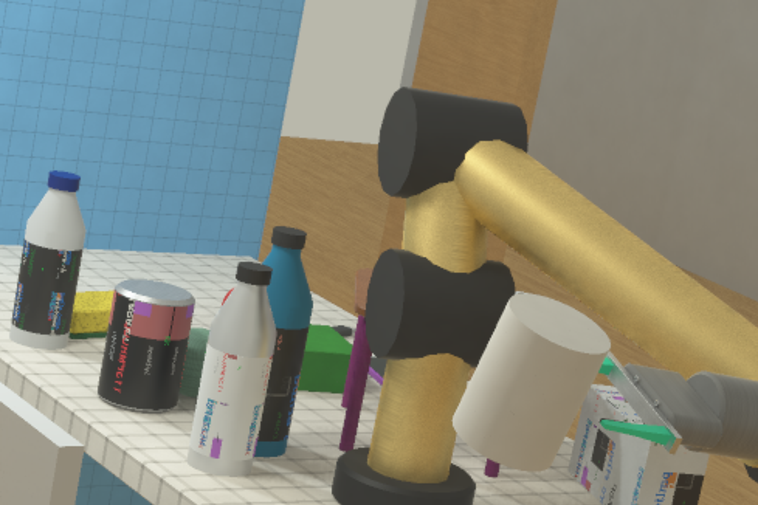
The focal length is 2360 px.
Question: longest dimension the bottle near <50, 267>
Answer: 0.6 feet

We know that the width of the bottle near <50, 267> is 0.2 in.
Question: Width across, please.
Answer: That 0.2 in doesn't fit this picture. I'd estimate 0.2 feet.

